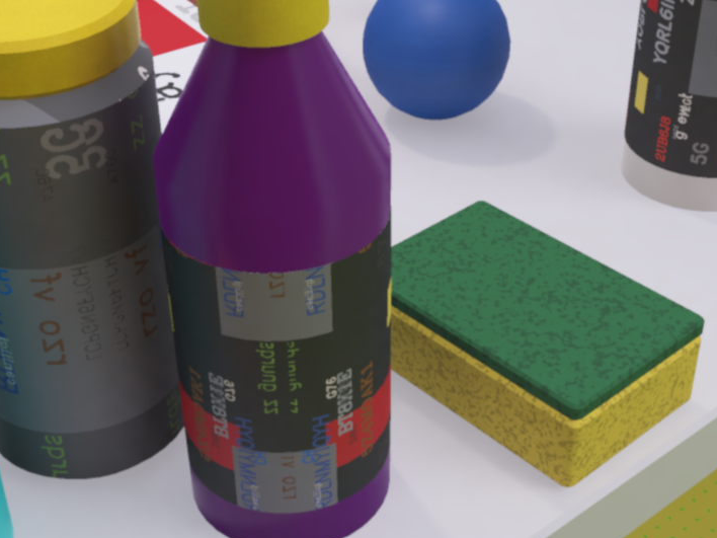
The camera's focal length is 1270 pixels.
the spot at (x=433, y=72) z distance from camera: 0.51 m.
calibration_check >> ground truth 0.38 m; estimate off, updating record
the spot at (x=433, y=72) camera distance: 0.38 m.
